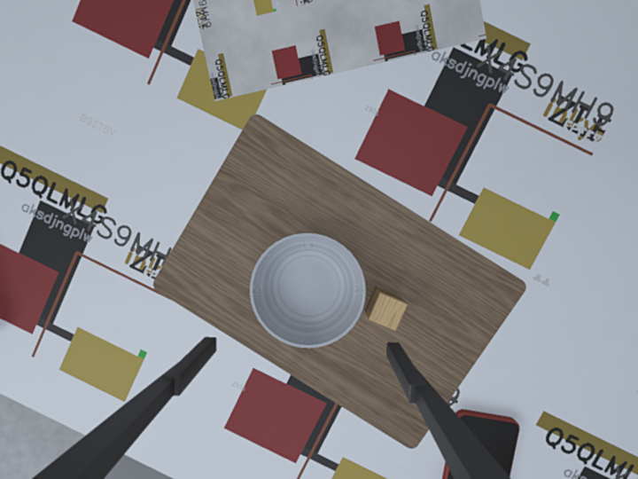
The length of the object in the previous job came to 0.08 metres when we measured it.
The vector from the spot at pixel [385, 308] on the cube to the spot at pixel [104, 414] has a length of 0.36 metres.
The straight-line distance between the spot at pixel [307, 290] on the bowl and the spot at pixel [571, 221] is 0.3 metres.
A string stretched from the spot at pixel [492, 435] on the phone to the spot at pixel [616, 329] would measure 0.18 metres.
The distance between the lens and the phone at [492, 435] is 0.29 metres.
